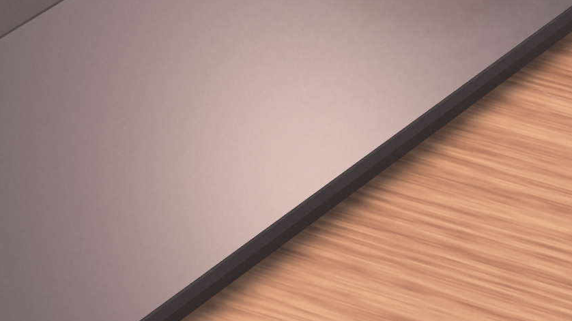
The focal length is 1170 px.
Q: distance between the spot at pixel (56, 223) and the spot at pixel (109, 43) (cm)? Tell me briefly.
The distance is about 4 centimeters.
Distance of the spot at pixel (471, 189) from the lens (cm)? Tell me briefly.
24 centimeters.
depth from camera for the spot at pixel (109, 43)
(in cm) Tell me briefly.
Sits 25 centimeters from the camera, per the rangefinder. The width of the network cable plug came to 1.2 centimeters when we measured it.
25 centimeters from the camera.
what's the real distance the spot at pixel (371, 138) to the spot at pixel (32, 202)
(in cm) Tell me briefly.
7 centimeters
